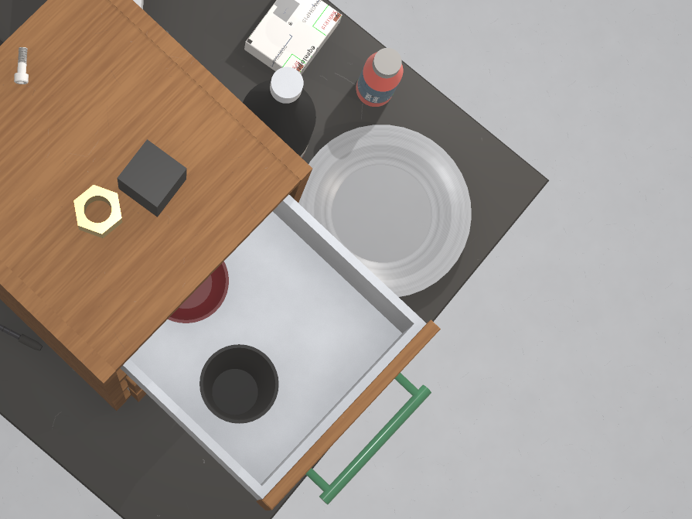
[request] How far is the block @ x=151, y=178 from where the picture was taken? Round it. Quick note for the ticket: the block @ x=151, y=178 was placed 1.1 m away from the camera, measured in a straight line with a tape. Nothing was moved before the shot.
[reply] 1.1 m
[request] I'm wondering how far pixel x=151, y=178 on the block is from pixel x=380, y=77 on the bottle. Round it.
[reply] approximately 0.4 m
